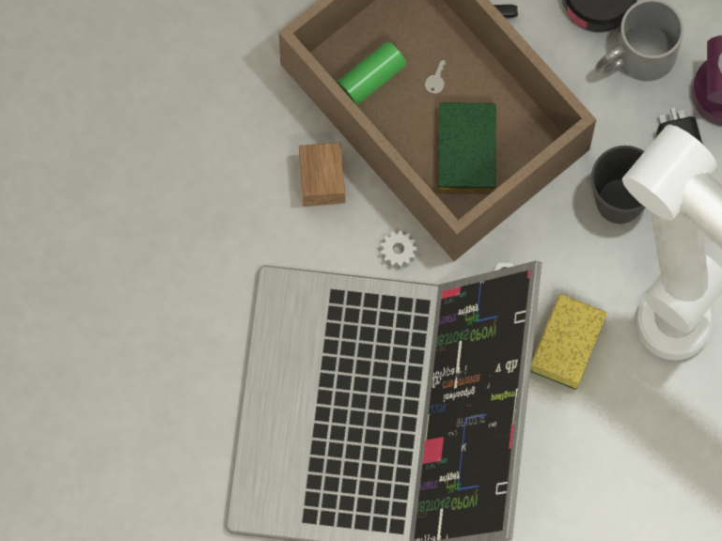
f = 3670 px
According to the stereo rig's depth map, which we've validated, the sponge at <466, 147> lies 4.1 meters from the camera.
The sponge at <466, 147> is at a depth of 4.1 meters.
